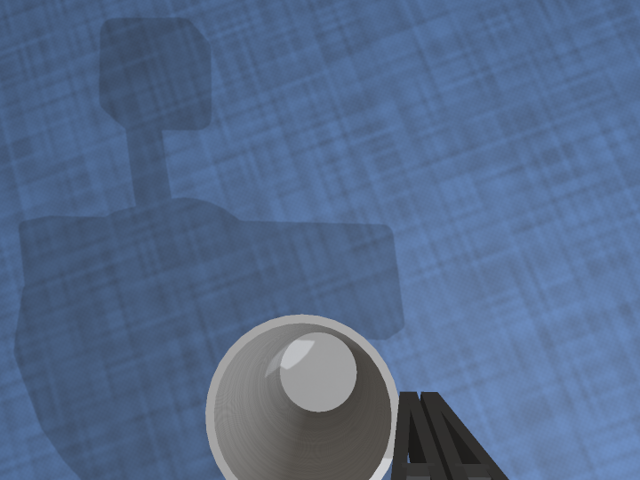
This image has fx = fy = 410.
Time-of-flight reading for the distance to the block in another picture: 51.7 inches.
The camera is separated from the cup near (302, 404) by 8.5 inches.
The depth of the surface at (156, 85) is 9.9 inches.
